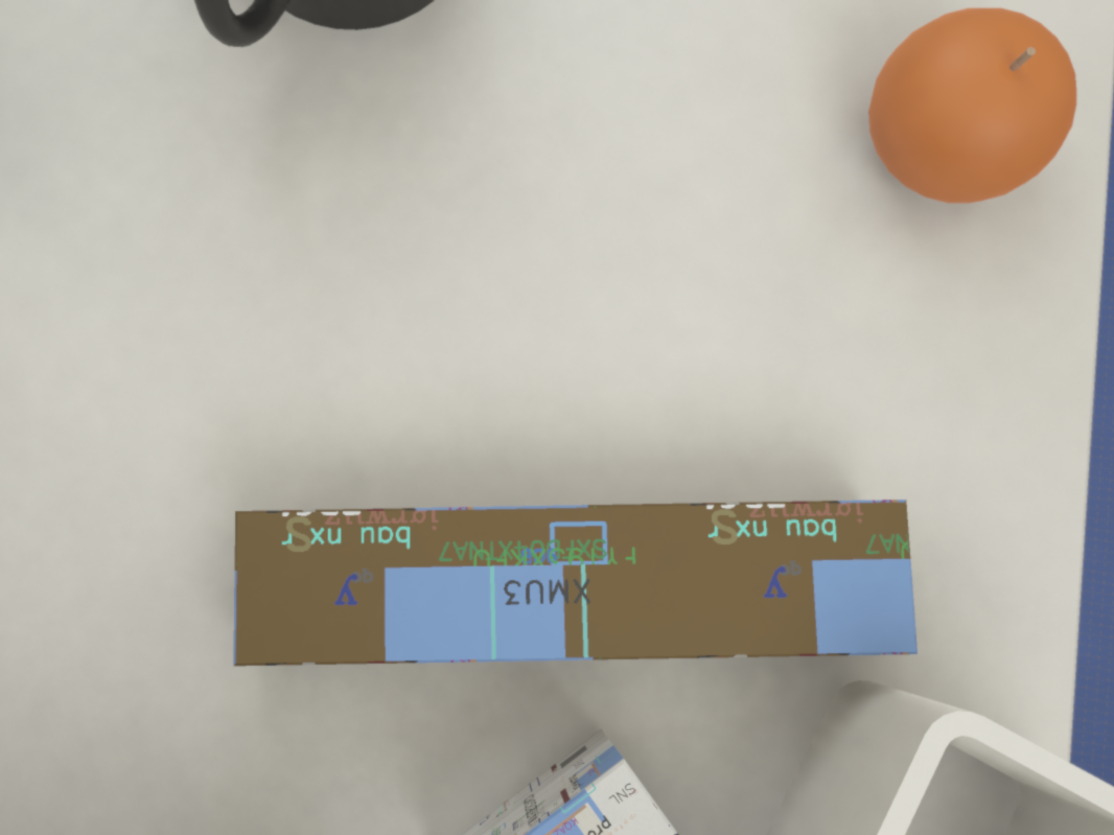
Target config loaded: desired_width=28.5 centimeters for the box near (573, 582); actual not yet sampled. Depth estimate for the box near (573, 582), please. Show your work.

Real span ≈ 4.6 cm
Opposite edges: (572, 505), (575, 659)
Span in pixels = √((575 - 572)² + (659 - 505)²) = 154 px
Focal length ≈ 1050 px
Depth = focal length × real span / span in pixels = 1050 × 4.6 / 154 = 31.4 cm
